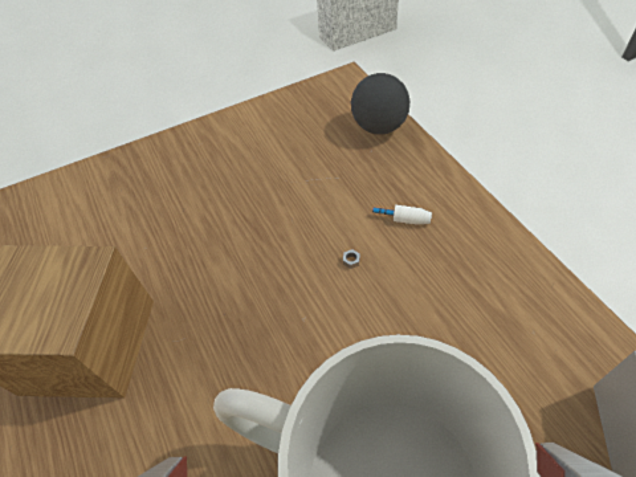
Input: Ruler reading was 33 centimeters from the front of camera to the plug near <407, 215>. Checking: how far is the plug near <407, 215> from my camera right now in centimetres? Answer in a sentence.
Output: The camera is 33 centimetres from the plug near <407, 215>.
